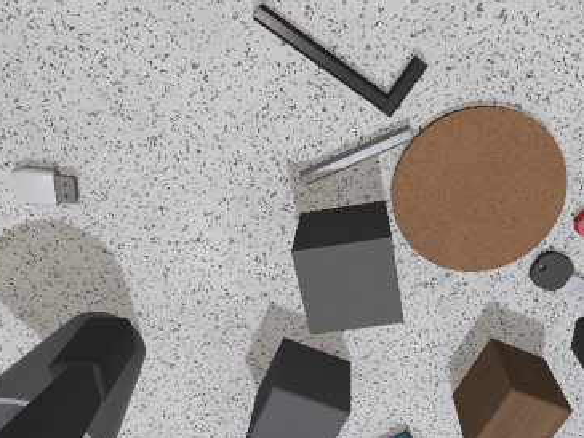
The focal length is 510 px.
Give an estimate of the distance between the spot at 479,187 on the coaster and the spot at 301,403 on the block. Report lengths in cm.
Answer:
~14.4 cm
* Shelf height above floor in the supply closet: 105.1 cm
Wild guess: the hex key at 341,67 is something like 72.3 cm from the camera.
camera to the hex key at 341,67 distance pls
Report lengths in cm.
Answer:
~23.2 cm
